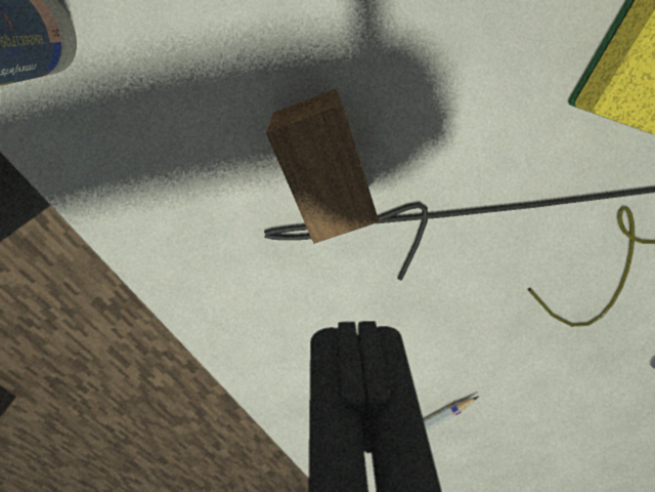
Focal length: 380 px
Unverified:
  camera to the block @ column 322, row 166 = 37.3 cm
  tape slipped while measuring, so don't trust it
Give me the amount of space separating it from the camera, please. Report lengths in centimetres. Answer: around 19.4 cm
